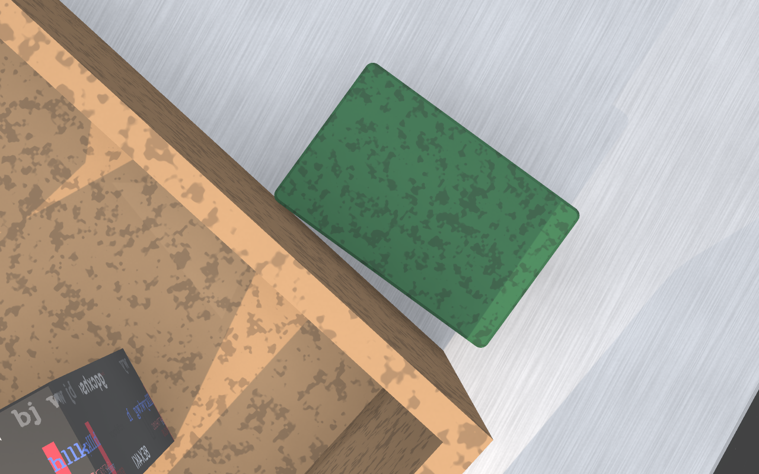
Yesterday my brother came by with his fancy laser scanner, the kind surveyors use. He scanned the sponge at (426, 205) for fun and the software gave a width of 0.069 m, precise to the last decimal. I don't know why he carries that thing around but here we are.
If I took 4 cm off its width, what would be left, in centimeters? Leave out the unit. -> 2.9
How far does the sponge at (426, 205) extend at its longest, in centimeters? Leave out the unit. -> 10.6
